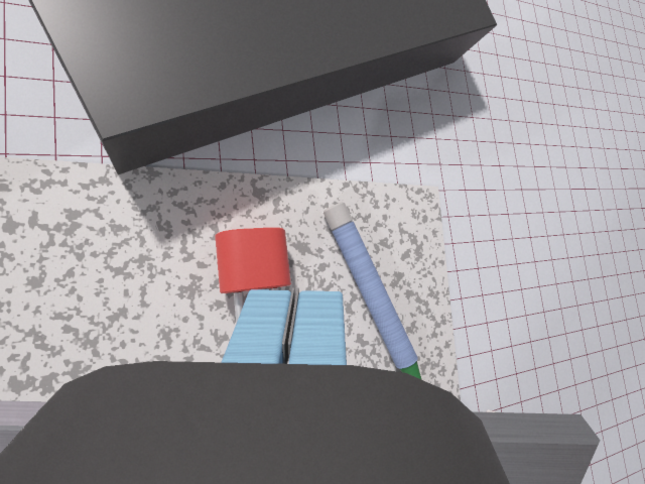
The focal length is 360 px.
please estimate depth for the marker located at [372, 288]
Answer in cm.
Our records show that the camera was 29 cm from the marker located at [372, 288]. 29 cm
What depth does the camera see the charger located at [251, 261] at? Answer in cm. 24 cm
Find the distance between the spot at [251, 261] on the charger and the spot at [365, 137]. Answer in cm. 17 cm
